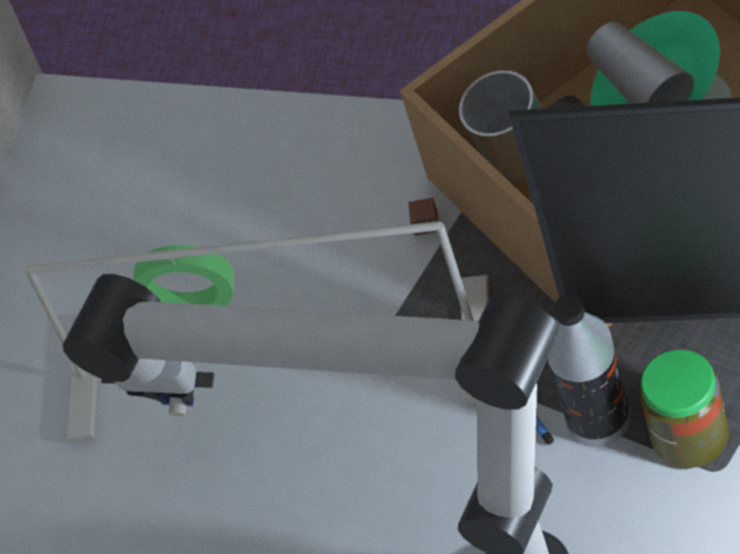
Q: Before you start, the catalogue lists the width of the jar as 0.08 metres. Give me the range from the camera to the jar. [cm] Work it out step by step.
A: Physical span = 8.0 cm, as given
Edges: (645, 418), (721, 399)
Apparent span = √((721 − 645)² + (418 − 399)²) = 78 px
Focal length ≈ 3400 px
Depth = focal length × physical span / apparent span = 3400 × 8.0 / 78 = 348.7 cm
